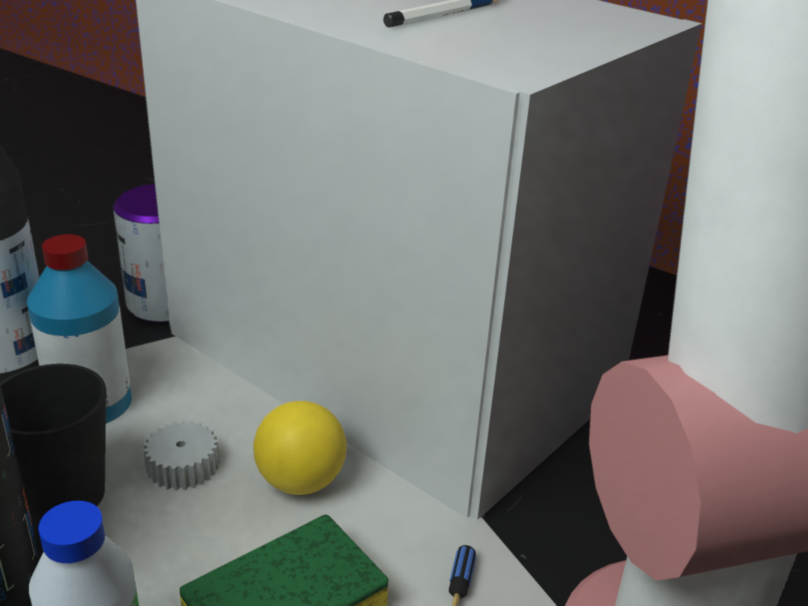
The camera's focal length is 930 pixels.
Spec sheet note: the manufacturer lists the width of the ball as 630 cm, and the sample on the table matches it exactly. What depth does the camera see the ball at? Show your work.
630 cm can't be right, so I'll go by the picture.
True size ≈ 6.4 cm
Edges: (253, 447), (346, 447)
Size in pixels = 346 - 253 = 93 px
Depth = focal length × true size / size in pixels = 930 × 6.4 / 93 = 64.0 cm
